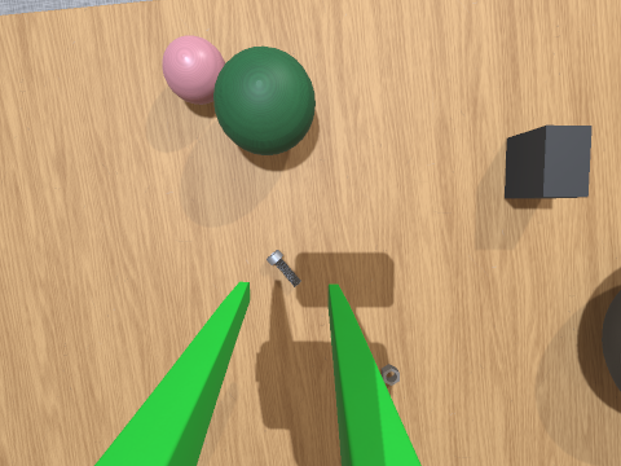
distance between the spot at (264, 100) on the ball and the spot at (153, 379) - 23.4 cm.
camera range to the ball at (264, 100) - 16.1 cm.
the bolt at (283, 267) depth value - 22.8 cm.
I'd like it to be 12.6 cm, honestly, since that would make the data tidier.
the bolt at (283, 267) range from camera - 22.8 cm.
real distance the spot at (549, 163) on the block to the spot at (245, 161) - 21.4 cm.
